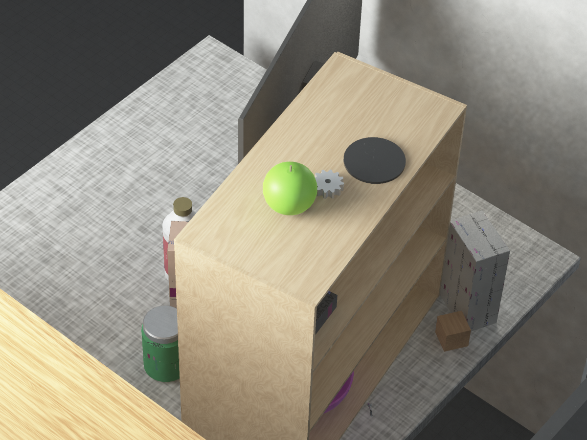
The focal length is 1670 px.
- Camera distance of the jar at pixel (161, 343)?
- about 2.54 meters
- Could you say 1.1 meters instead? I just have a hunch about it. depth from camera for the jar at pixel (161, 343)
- about 2.54 meters
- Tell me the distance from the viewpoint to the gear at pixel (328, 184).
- about 2.29 meters
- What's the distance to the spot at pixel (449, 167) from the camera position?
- about 2.52 meters
